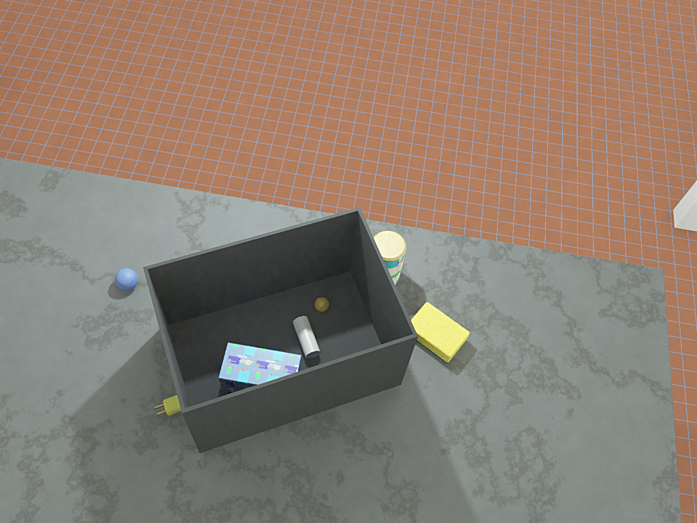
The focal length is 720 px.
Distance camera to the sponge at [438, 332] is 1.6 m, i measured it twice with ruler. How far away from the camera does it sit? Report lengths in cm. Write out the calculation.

Distance ≈ 160.0 cm (given)
There's nothing to calculate: the depth is 160.0 cm.
